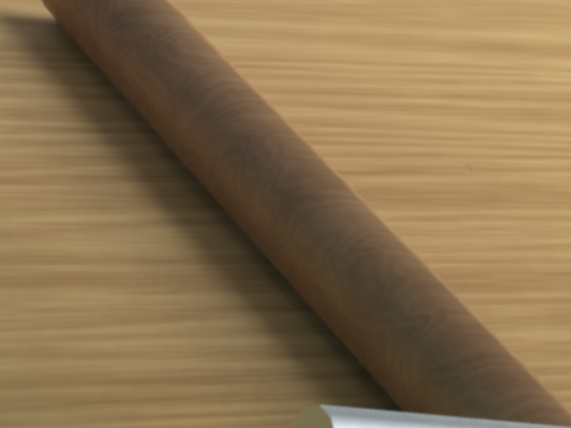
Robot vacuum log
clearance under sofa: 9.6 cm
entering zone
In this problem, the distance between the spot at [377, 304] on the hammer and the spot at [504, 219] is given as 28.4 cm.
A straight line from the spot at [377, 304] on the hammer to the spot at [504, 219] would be 28.4 cm long.
